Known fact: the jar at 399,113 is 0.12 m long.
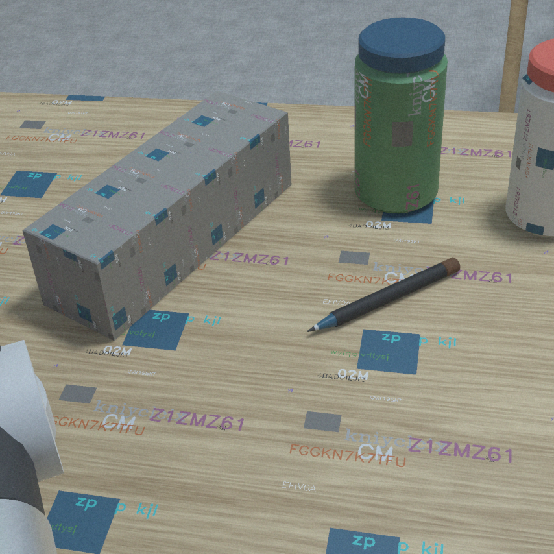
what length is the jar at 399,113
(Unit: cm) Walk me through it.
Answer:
True size = 12.0 cm (from the question)
So the length is 12.0 cm.
